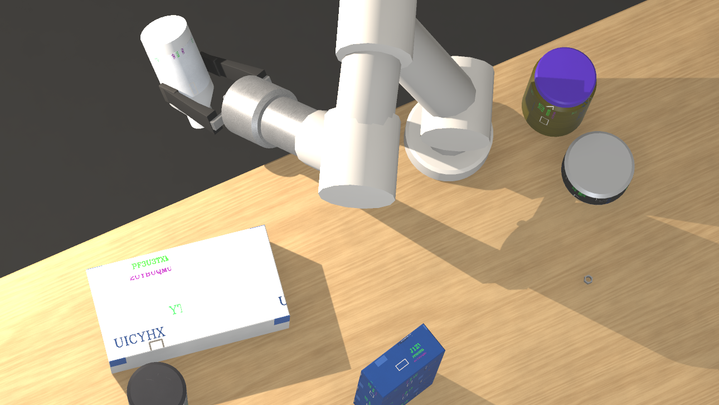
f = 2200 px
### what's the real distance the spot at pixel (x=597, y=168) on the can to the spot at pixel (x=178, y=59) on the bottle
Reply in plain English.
Measured point to point, the spot at pixel (x=597, y=168) on the can and the spot at pixel (x=178, y=59) on the bottle are 53 centimeters apart.

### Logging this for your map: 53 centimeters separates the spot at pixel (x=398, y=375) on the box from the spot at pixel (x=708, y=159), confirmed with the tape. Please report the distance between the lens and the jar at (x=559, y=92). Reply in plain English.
The range from the camera to the jar at (x=559, y=92) is 257 centimeters.

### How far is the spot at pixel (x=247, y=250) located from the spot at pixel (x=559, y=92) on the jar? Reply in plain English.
Going straight from the spot at pixel (x=559, y=92) on the jar to the spot at pixel (x=247, y=250) covers 41 centimeters.

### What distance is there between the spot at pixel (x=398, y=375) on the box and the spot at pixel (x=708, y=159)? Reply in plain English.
The segment joining the spot at pixel (x=398, y=375) on the box and the spot at pixel (x=708, y=159) has a length of 53 centimeters.

